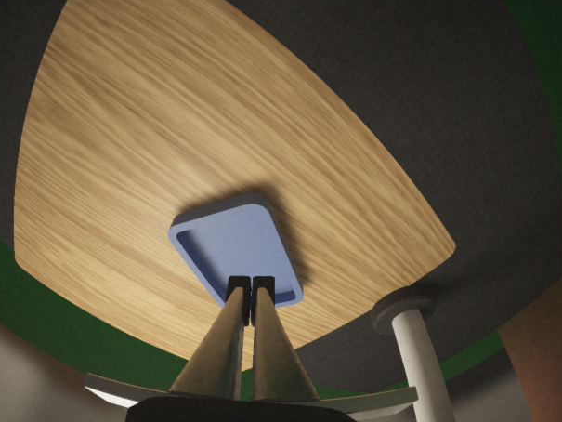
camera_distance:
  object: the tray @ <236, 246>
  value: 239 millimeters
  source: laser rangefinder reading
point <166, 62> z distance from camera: 148 millimeters.
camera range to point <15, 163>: 176 millimeters.
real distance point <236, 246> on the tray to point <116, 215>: 119 millimeters.
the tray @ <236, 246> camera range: 239 millimeters.
